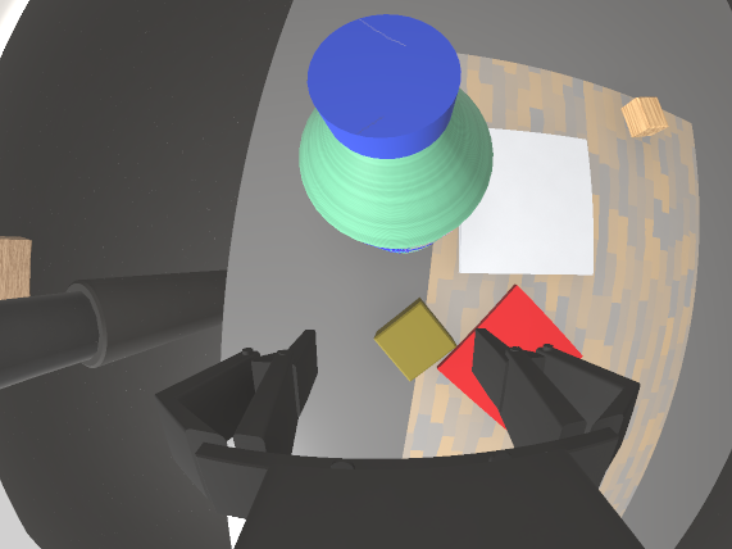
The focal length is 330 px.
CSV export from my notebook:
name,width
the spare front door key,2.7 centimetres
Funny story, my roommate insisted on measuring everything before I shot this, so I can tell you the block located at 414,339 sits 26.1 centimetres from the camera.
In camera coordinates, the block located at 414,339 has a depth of 26.1 centimetres.
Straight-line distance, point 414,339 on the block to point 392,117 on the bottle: 21.1 centimetres.
